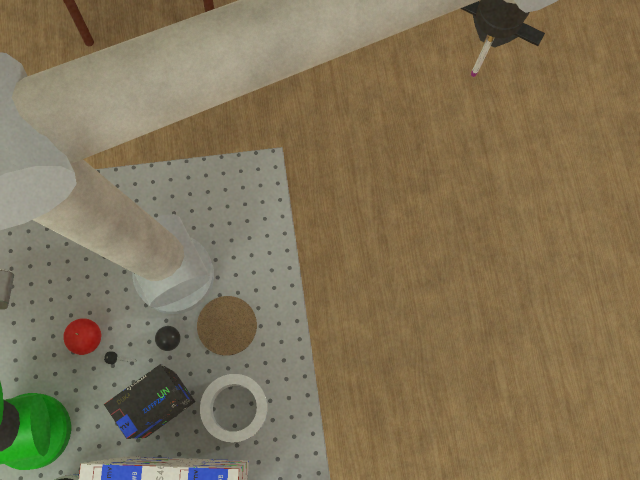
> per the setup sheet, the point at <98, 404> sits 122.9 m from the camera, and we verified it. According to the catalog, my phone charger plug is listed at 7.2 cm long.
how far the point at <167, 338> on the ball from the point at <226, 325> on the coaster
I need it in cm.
Roughly 10.6 cm.
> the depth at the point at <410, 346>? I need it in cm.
204.3 cm from the camera.
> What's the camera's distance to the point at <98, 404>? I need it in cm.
122.9 m can't be right. It looks like about 122.9 cm.
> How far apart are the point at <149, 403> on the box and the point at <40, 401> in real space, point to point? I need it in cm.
17.6 cm
